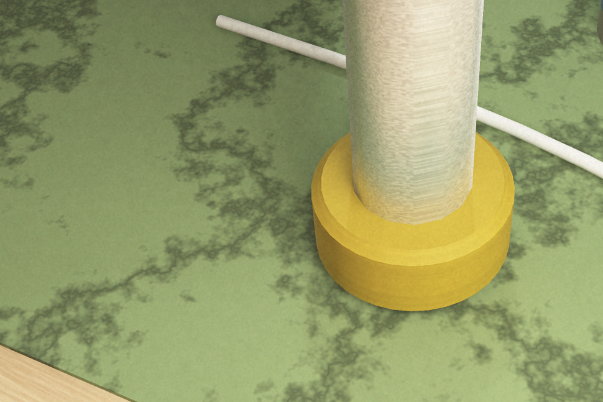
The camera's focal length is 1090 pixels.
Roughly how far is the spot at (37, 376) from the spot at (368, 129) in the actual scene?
155 mm
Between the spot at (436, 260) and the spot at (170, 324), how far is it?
105 mm
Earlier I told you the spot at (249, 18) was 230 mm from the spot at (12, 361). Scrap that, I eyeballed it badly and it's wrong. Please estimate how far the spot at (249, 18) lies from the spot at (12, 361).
209 mm
